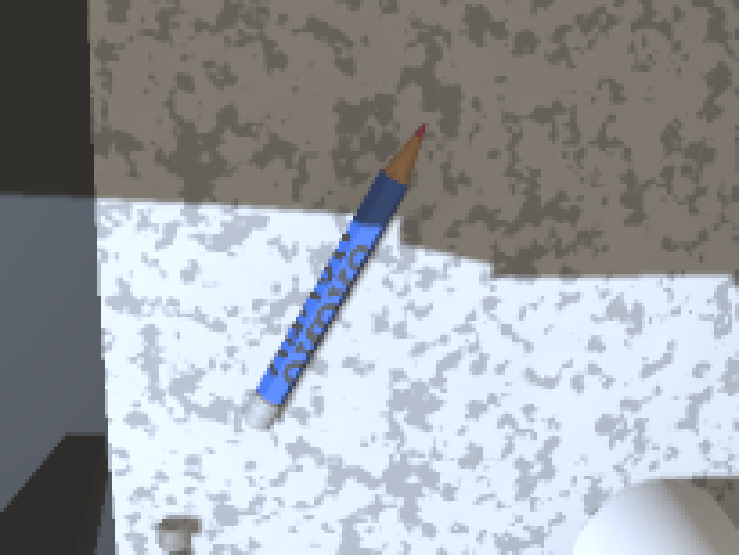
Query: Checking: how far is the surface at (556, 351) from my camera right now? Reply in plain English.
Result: I'd estimate 279 millimetres.
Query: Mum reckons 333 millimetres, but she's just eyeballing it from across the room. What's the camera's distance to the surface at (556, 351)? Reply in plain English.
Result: 279 millimetres, roughly.
